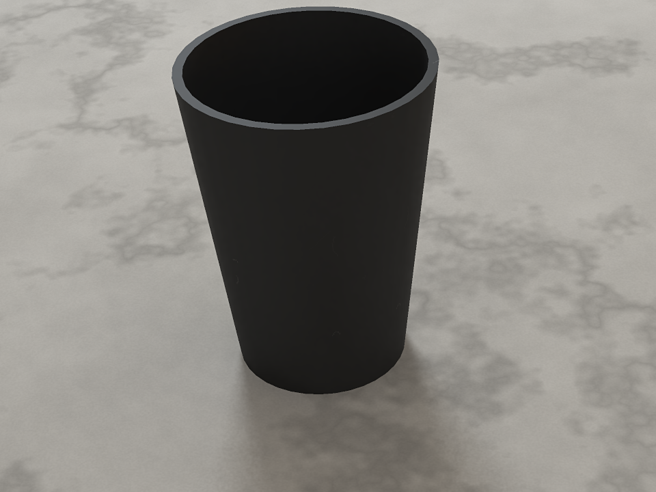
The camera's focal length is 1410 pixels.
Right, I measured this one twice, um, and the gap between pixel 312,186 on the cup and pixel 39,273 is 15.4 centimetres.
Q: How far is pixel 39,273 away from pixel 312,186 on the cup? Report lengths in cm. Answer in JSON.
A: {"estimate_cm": 15.4}
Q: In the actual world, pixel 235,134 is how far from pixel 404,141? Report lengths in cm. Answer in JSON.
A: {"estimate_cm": 4.7}
